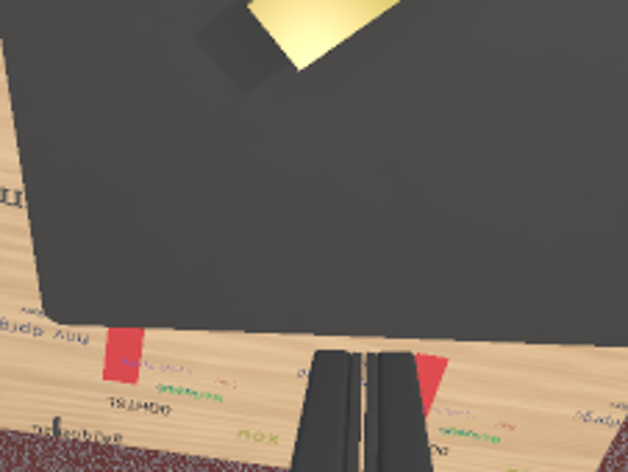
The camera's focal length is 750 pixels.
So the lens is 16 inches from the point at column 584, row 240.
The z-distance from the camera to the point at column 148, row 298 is 17.2 inches.
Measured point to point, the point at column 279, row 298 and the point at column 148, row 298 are 2.9 inches apart.
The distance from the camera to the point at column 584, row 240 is 16 inches.
